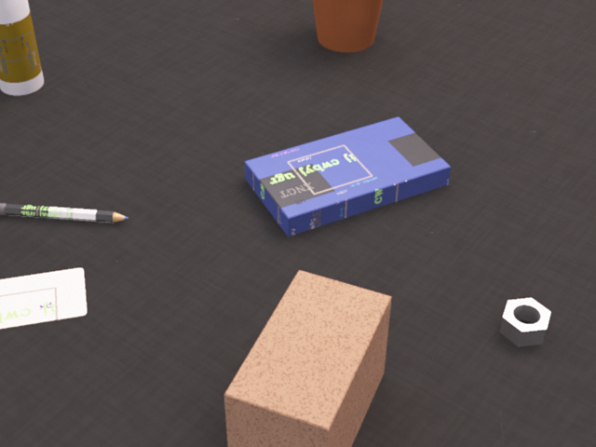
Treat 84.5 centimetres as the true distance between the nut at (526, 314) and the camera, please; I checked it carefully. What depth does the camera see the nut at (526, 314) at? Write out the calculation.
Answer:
Distance from the camera: about 84.5 cm (as stated)
There's nothing to calculate: the depth is 84.5 cm.
